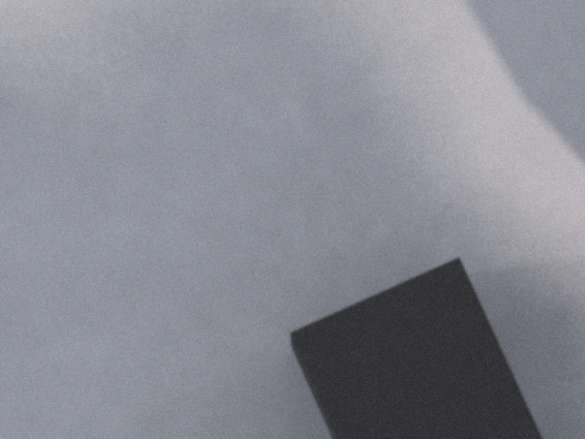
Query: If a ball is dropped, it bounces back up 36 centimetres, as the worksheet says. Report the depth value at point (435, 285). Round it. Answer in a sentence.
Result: The z-distance from the camera to point (435, 285) is 46 centimetres.
